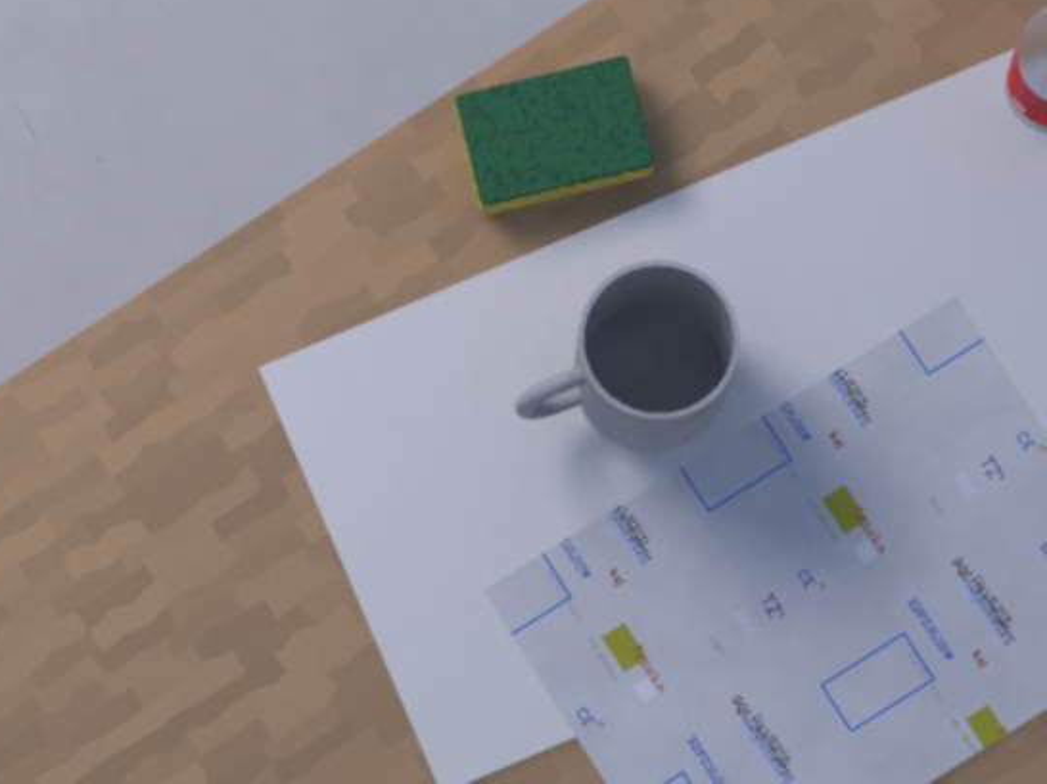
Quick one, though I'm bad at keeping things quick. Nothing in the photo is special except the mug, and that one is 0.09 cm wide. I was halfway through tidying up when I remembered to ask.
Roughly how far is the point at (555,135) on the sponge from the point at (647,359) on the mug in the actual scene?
I get 0.13 m.
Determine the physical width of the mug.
I think there's been a mix-up: it looks like 0.09 m, not 0.09 cm.
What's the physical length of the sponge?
About 0.1 m, I think.
